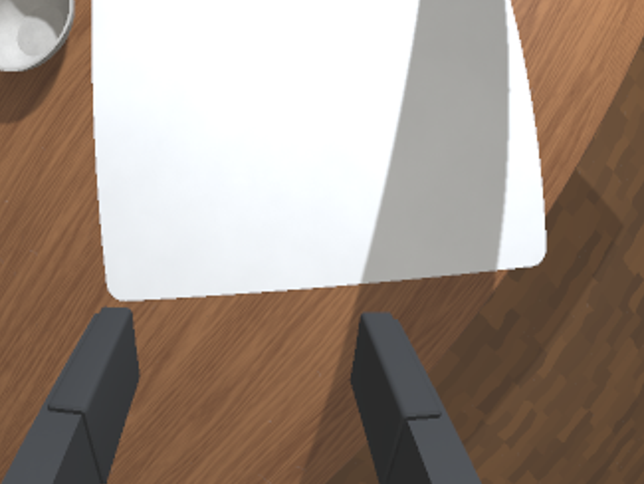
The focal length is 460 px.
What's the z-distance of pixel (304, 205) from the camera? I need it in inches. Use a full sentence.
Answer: Pixel (304, 205) has a depth from the camera of 14.7 inches.
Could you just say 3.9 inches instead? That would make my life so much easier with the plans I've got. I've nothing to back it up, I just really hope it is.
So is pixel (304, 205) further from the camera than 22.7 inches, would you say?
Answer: no
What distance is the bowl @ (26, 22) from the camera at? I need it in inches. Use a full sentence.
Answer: The depth of the bowl @ (26, 22) is 13.5 inches.
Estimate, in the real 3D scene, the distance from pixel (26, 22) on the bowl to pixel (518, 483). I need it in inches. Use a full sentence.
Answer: Measured in 3D, the distance from pixel (26, 22) on the bowl to pixel (518, 483) is 66.4 inches.
